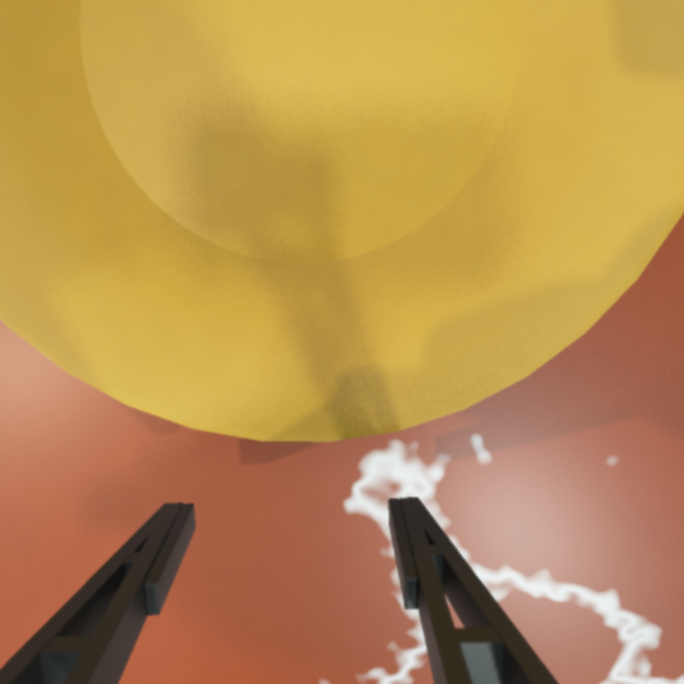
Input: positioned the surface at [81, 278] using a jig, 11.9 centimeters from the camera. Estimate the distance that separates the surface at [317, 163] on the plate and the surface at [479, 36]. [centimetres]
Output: 4.1 centimeters
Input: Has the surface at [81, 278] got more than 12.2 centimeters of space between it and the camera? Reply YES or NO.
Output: NO
